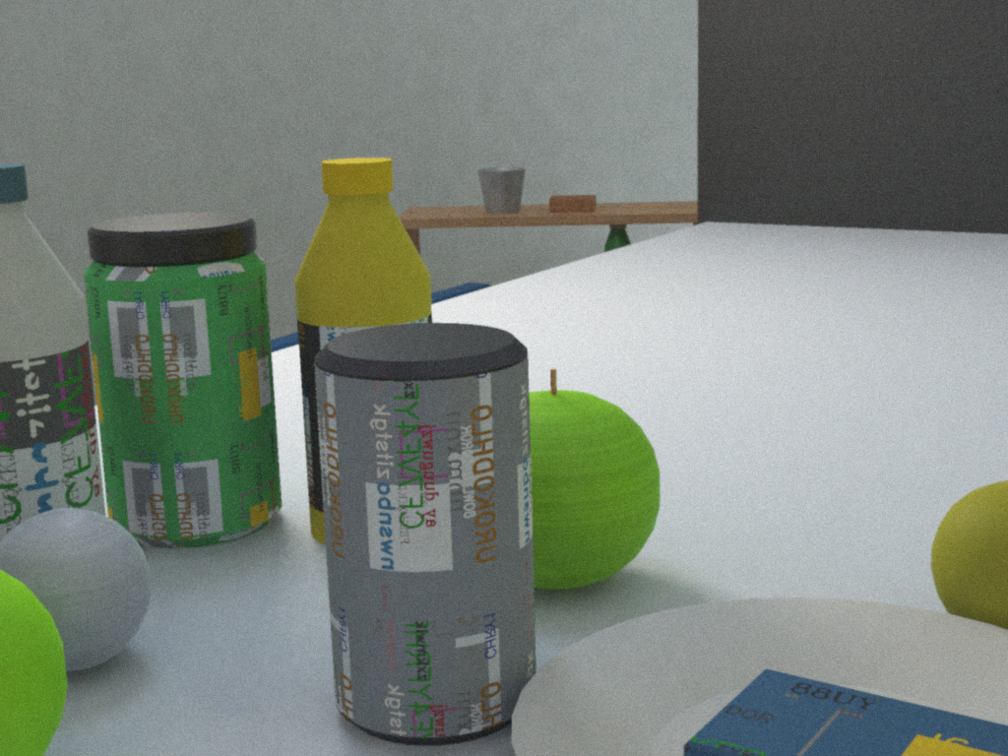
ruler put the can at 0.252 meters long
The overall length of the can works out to 0.252 meters.
